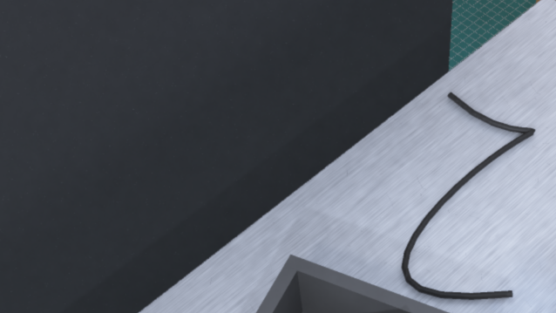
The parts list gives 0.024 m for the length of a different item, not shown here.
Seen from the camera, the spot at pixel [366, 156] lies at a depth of 1.119 m.
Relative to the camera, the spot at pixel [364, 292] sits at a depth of 0.921 m.
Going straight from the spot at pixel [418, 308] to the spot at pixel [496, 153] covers 0.261 m.
